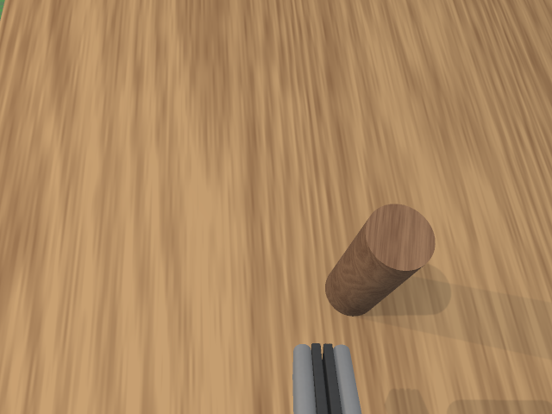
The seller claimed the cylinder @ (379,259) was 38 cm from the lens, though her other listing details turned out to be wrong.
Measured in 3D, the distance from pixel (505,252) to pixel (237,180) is 14.3 cm.
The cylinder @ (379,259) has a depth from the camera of 16 cm.
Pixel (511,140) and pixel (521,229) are 5.8 cm apart.
